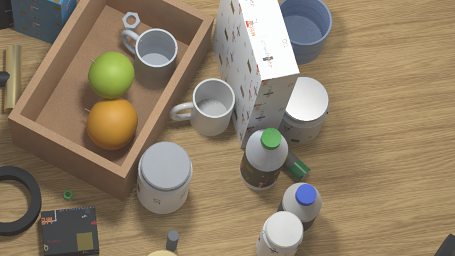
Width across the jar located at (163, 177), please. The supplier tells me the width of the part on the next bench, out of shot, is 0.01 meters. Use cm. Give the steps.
Depth ≈ 181.5 cm
Endpoints: (137, 174), (190, 180)
Size in pixels = √((190 - 137)² + (180 - 174)²) = 53 px
Focal length ≈ 1220 px
Real size = depth × size in pixels / focal length = 181.5 × 53 / 1220 = 7.9 cm
